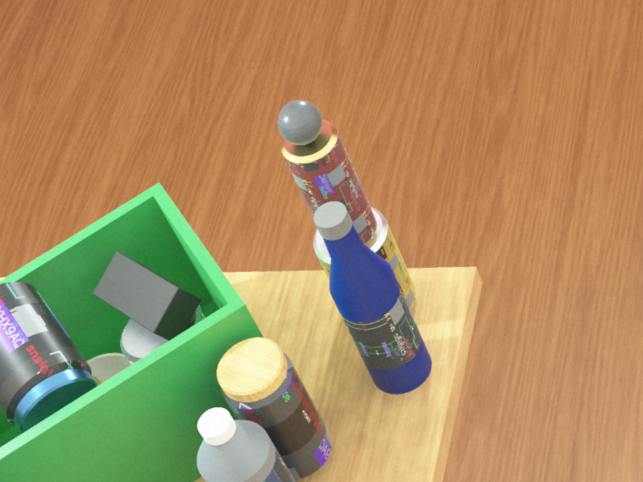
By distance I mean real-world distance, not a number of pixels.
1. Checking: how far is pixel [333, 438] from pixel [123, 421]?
21 centimetres
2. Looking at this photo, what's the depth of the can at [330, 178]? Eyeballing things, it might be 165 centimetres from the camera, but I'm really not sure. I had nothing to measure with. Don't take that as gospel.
154 centimetres
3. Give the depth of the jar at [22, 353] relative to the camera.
153 centimetres
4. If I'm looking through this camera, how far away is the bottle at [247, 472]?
148 centimetres
